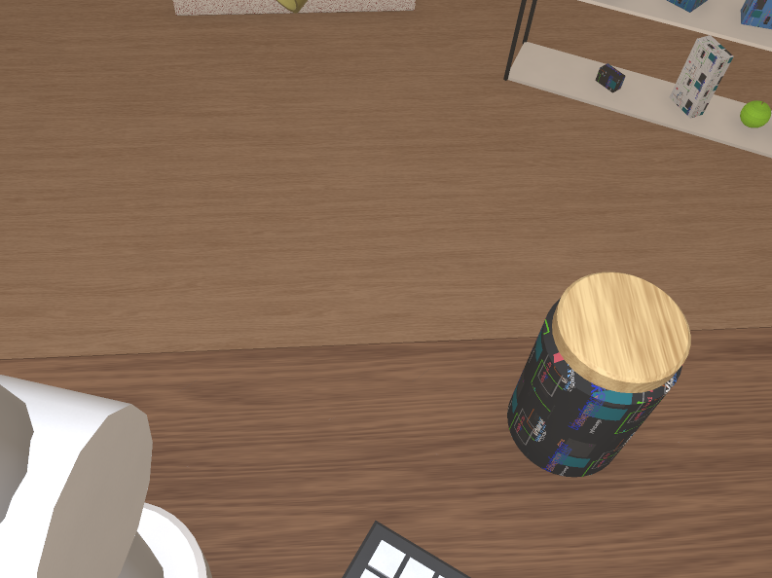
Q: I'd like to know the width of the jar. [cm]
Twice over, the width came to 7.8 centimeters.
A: 7.8 cm
